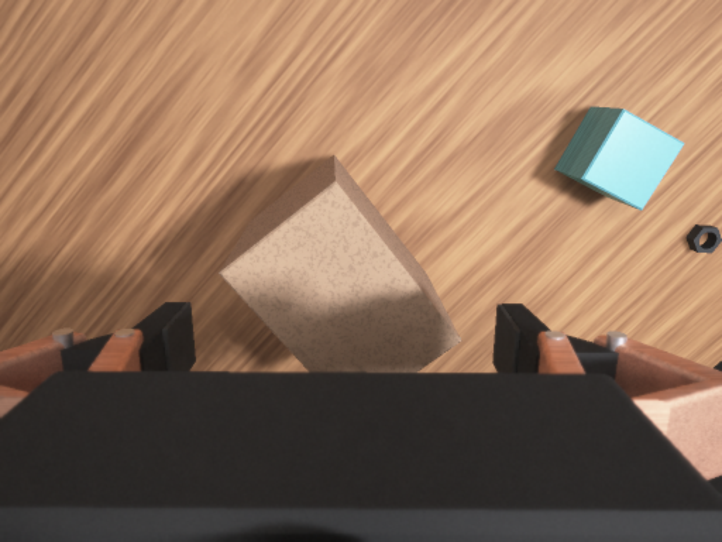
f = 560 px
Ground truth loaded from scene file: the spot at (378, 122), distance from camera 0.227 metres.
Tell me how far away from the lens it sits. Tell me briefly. I'll go with the given 0.227 metres.
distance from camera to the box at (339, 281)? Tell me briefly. The camera is 0.172 metres from the box at (339, 281).
